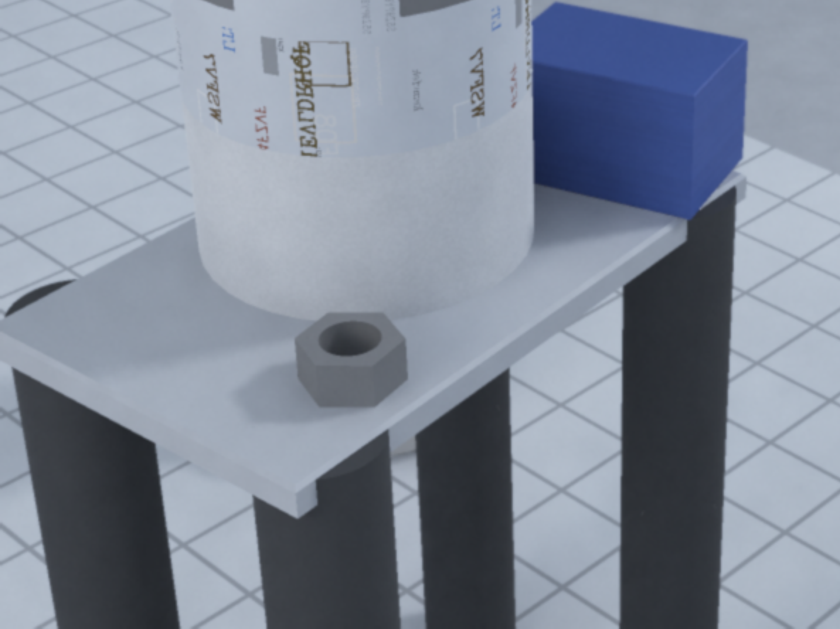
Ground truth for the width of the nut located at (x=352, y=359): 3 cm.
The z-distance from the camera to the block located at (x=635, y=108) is 62 cm.
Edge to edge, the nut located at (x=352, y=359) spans 3 cm.
